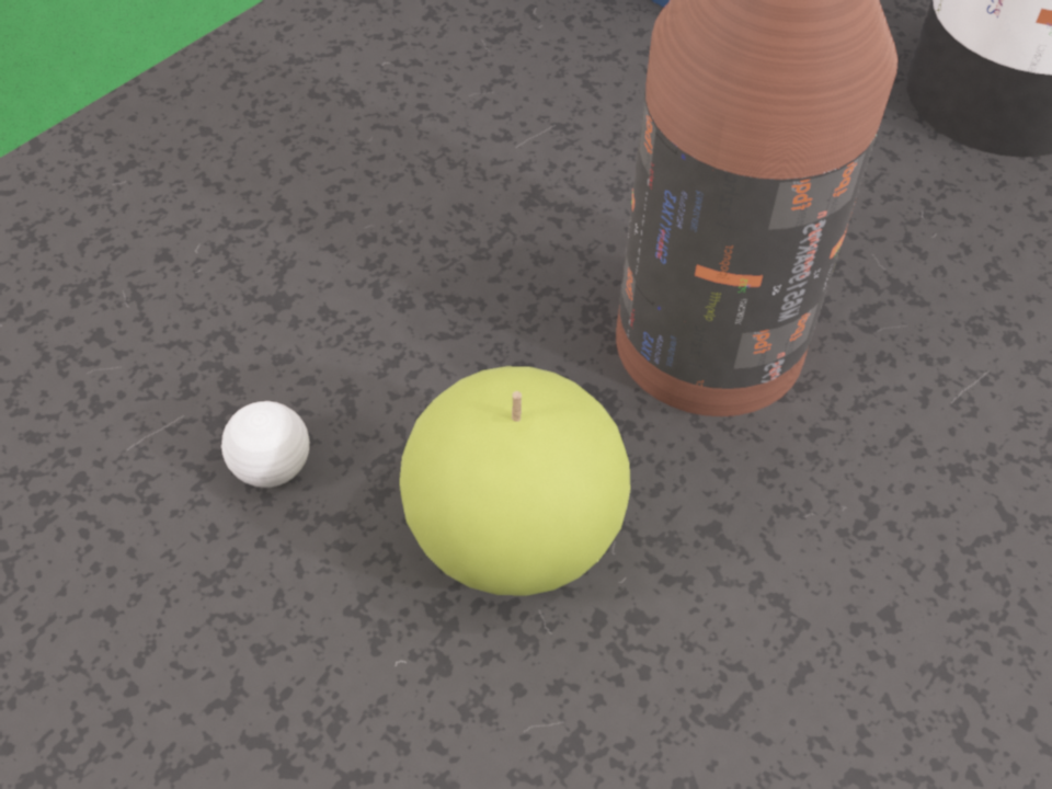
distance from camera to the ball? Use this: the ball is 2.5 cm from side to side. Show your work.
Physical span = 2.5 cm (given)
Edges: (223, 444), (308, 444)
Span in the image = 308 − 223 = 85 px
Focal length ≈ 1220 px
Depth = focal length × physical span / span in the image = 1220 × 2.5 / 85 = 35.9 cm
